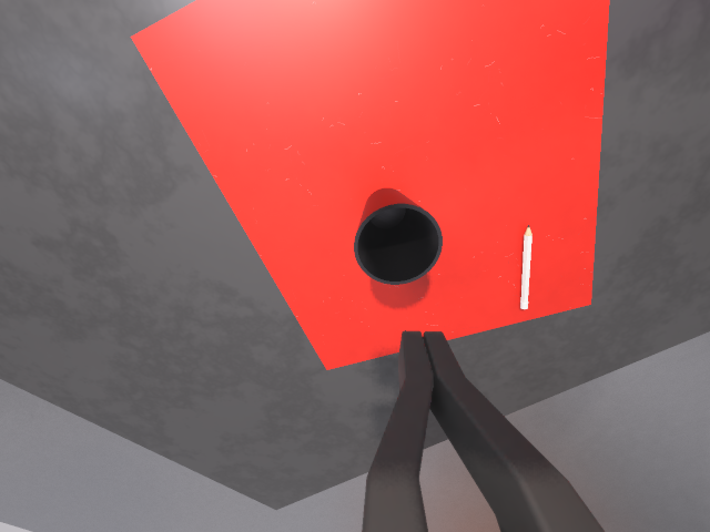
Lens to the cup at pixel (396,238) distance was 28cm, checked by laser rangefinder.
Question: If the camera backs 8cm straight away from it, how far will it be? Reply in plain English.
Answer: That comes to 36cm.

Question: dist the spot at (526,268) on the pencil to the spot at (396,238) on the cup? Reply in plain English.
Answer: I get 17cm.

